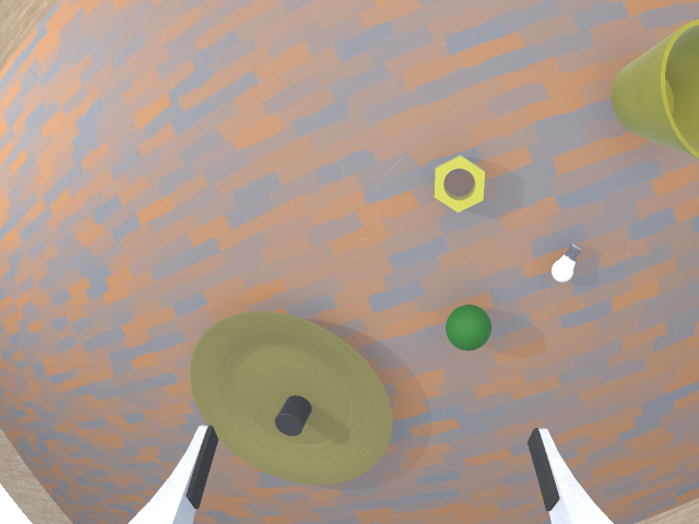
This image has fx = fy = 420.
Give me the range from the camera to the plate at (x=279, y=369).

42.3 cm

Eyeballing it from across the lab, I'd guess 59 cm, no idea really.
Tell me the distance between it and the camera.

42.3 cm

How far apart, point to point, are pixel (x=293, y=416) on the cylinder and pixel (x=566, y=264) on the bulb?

29.3 cm

